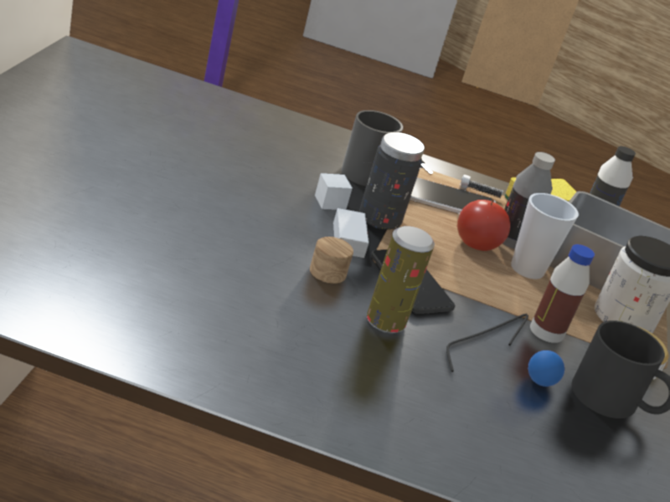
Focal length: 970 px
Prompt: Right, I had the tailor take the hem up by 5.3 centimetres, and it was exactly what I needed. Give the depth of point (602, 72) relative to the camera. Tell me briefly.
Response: Around 409.8 centimetres.

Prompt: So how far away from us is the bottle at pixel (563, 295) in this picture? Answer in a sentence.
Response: It's about 126.1 centimetres away.

